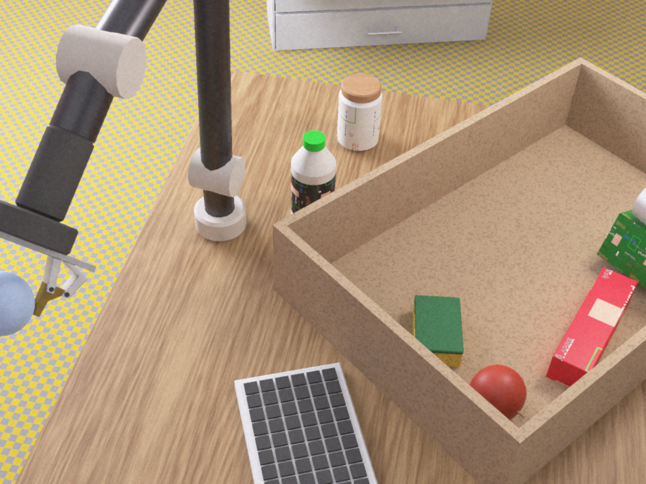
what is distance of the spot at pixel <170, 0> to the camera It's 296 cm away.
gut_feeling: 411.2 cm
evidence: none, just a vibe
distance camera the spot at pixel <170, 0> Maybe 296 cm.
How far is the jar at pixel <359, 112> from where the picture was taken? Approximately 133 cm.
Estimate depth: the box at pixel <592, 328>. Around 108.8 cm.
